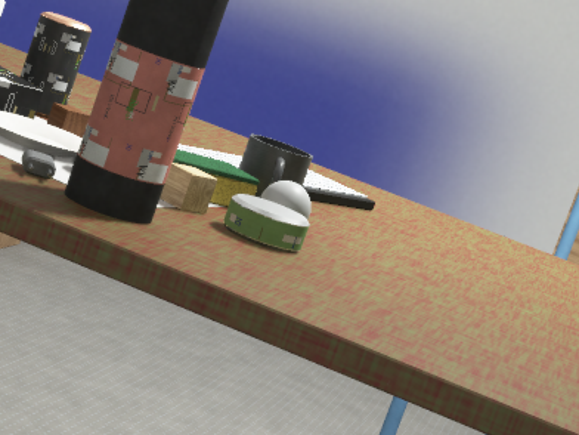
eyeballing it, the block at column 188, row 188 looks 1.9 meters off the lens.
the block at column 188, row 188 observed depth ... 1.59 meters
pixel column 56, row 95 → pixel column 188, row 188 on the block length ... 0.37 meters
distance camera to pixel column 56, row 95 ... 1.88 meters
